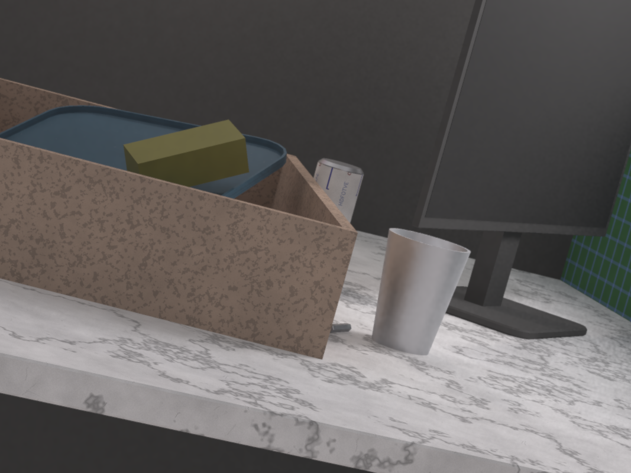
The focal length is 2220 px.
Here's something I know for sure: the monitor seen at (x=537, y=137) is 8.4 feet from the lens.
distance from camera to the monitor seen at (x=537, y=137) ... 8.4 feet.
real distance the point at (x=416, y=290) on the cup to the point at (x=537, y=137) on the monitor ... 1.5 feet.
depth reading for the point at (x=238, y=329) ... 6.6 feet.
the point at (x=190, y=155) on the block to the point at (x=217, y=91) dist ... 2.7 feet.
